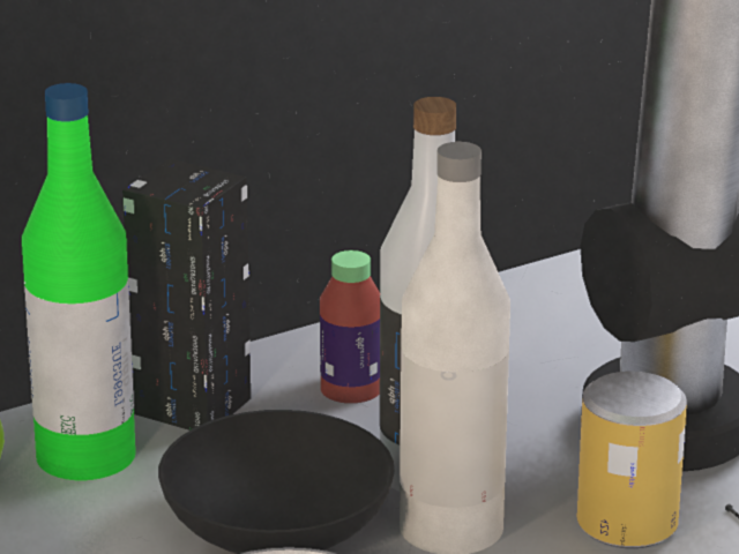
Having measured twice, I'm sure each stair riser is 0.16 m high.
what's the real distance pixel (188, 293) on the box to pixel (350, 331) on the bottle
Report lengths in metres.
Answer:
0.14
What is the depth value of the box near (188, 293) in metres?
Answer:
1.93
